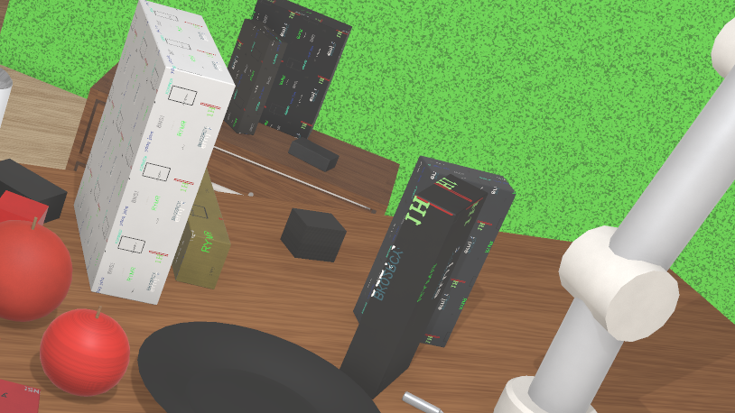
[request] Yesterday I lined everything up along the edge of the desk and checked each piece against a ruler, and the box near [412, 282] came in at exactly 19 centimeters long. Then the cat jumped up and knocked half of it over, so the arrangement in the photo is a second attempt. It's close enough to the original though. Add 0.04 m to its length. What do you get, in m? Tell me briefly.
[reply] That would be 0.23 m.
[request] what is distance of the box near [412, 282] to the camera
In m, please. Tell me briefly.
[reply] 1.17 m.
